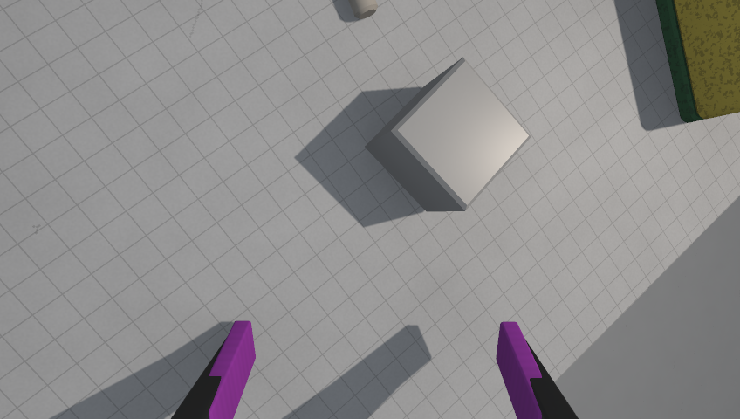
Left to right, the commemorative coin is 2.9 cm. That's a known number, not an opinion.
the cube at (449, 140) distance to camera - 11.5 cm
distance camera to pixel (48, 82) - 11.7 cm
